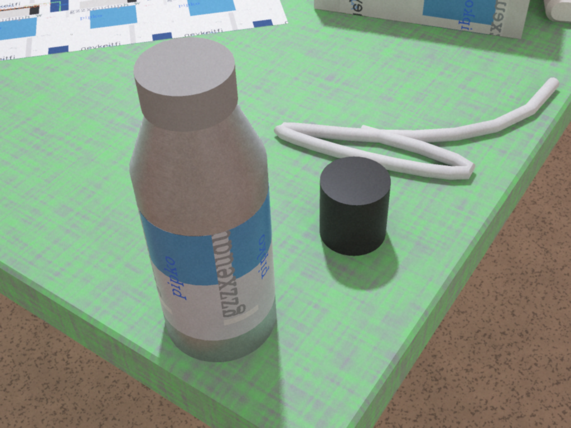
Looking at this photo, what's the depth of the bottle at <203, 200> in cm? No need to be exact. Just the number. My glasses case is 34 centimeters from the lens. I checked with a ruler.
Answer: 23
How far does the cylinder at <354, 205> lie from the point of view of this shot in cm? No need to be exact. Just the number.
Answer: 31
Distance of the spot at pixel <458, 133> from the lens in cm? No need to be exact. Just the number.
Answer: 38
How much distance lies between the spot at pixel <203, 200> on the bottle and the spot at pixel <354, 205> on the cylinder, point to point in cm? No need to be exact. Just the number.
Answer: 9
